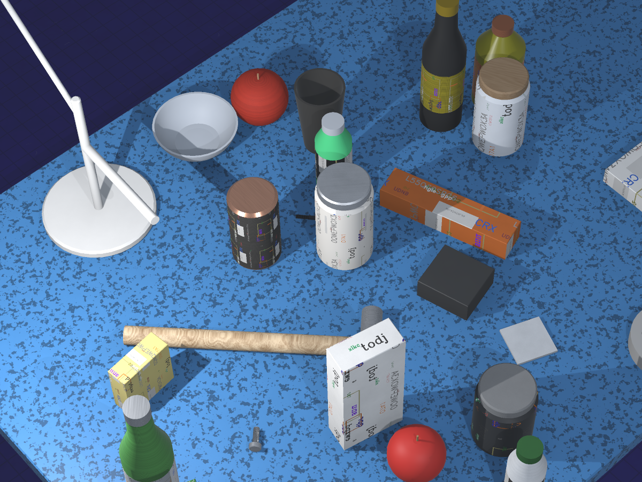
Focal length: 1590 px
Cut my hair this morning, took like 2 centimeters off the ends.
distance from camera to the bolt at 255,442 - 194 centimeters
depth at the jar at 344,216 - 200 centimeters
